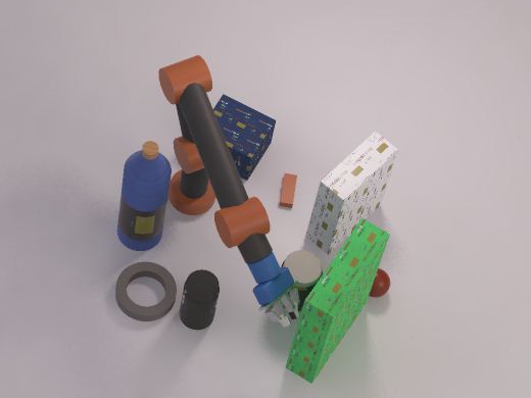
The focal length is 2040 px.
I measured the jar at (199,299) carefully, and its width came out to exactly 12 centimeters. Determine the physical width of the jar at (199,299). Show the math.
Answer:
Real size ~ 12.0 cm (given)
No estimate is needed, so the answer is 12.0 cm.
